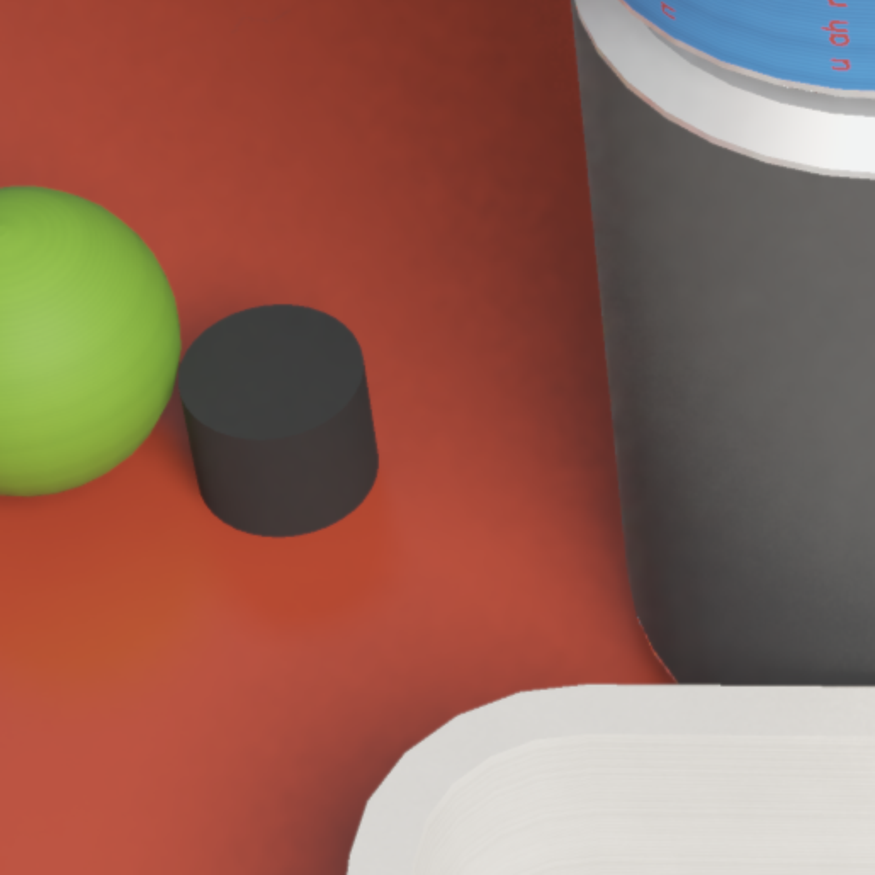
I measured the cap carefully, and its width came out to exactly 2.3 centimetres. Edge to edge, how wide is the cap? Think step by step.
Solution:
Physical size = 2.3 cm (as stated)
No estimate is needed, so the answer is 2.3 cm.
